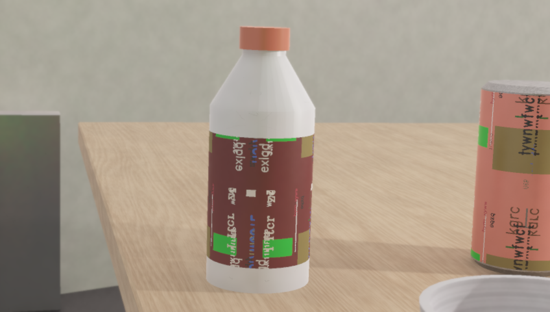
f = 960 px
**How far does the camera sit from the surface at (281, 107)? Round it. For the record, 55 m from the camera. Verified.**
Roughly 55 centimeters. The 55 m figure must have the wrong number or unit.

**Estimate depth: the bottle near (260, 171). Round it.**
55 centimeters

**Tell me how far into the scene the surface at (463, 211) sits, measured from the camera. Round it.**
82 centimeters

